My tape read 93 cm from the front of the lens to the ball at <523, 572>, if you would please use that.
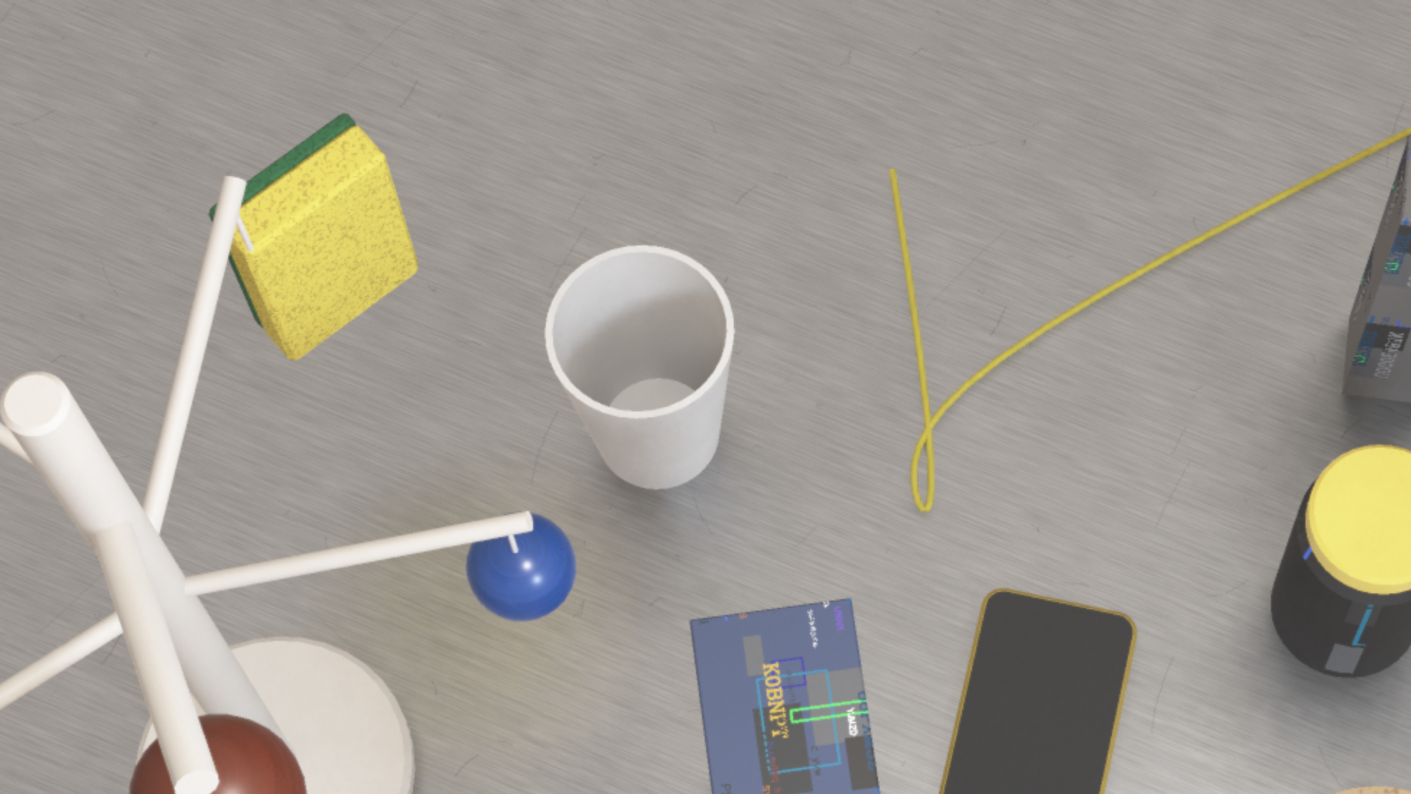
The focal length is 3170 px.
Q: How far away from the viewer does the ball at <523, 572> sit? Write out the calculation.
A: Distance from the camera ≈ 93.0 cm (your figure)
No estimate is needed, so the answer is 93.0 cm.
